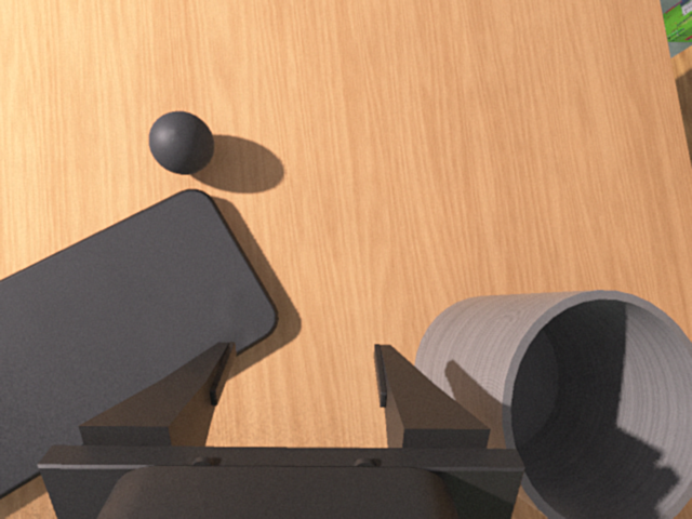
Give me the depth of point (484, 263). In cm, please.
around 21.6 centimeters
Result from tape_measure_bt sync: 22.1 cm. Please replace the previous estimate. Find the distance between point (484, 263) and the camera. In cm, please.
22.1 centimeters
